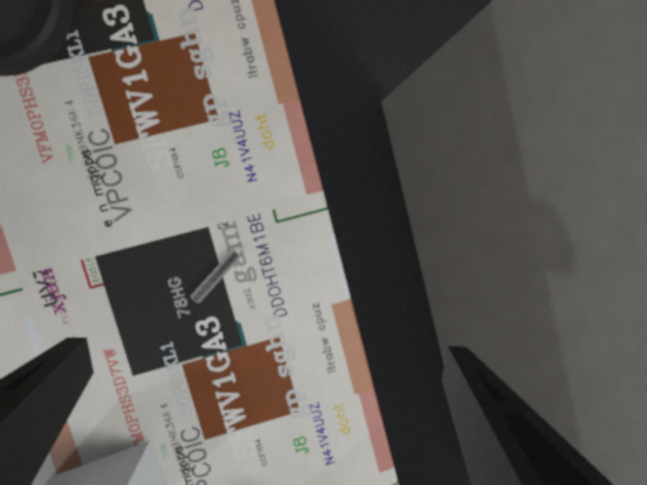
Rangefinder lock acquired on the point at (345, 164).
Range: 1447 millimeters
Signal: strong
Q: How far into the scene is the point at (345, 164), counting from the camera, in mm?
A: 1447 millimeters, as you mentioned.
